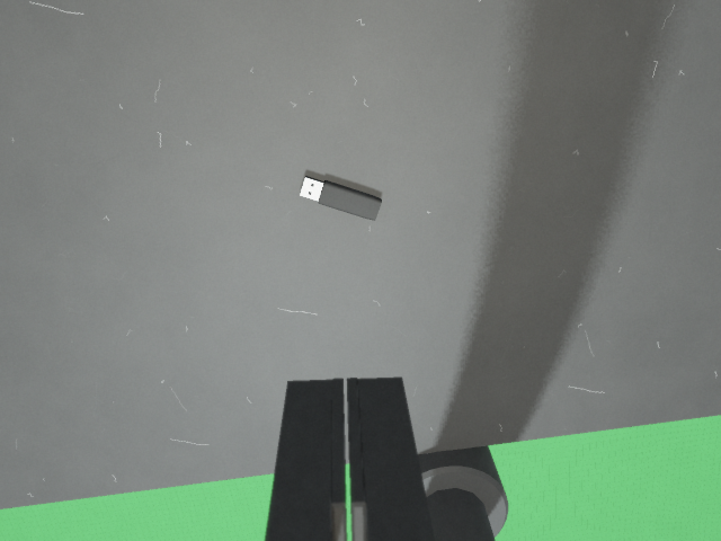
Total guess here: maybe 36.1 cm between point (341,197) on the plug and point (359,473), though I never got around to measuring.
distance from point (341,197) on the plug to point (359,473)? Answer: about 26.1 cm
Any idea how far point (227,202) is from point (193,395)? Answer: about 14.5 cm
